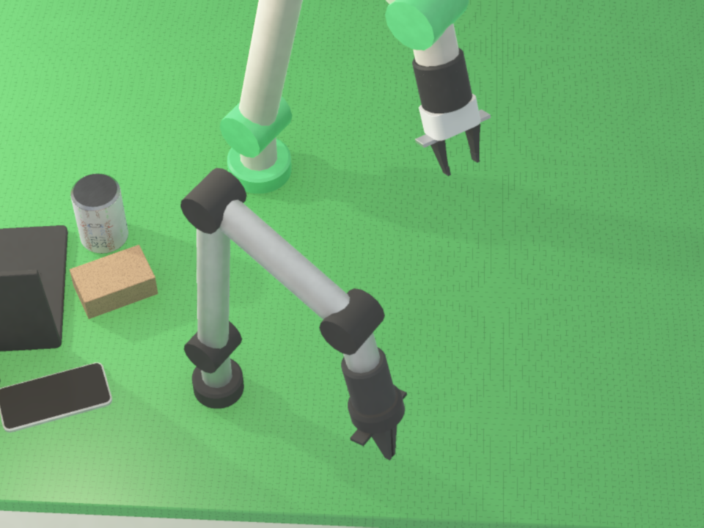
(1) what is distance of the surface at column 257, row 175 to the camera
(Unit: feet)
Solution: 8.3 feet
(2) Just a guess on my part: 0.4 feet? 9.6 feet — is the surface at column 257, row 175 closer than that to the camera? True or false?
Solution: true
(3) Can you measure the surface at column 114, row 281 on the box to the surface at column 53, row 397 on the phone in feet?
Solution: 0.6 feet
